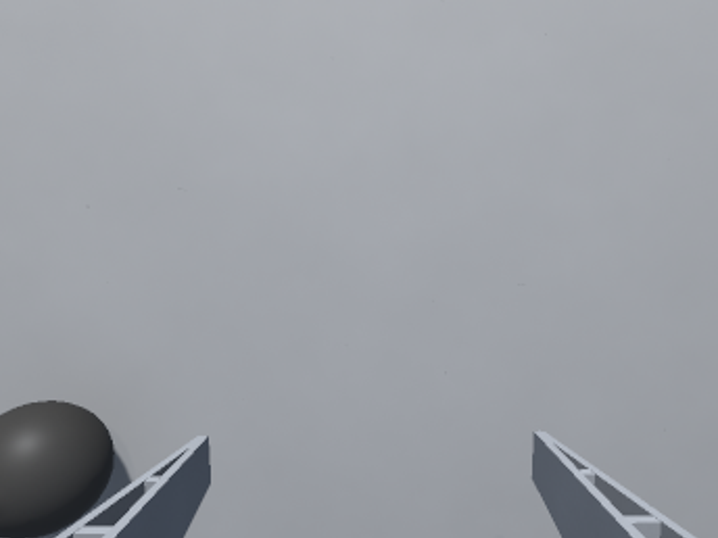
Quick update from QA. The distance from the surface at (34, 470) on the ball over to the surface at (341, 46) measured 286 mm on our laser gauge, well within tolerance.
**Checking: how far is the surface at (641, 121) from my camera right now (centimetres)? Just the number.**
30

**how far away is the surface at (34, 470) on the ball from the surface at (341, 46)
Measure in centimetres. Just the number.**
28.6

